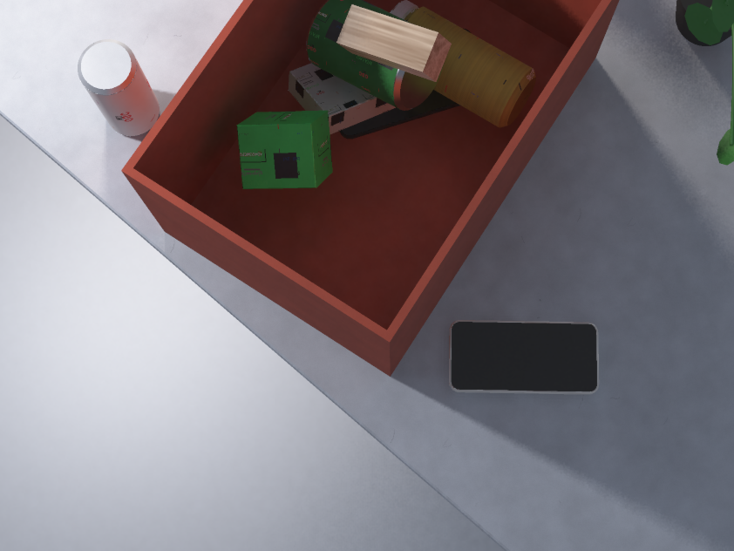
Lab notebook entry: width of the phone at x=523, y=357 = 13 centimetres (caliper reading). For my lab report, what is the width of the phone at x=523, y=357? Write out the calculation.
Actual size = 13.0 cm (from the question)
Answer: 13.0 cm
